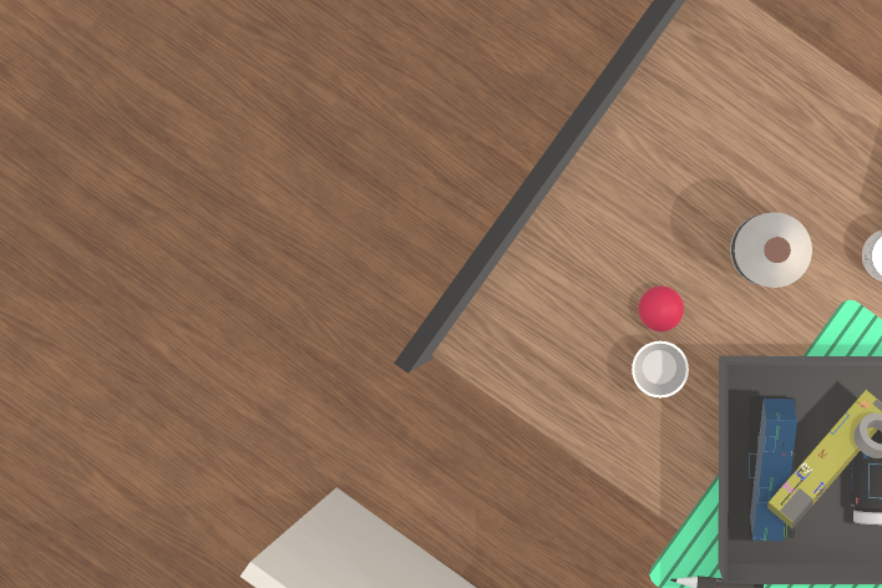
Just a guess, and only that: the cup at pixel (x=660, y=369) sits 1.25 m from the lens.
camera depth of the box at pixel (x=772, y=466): 4.12 m
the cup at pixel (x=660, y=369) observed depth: 4.27 m
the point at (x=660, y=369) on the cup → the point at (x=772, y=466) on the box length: 0.23 m
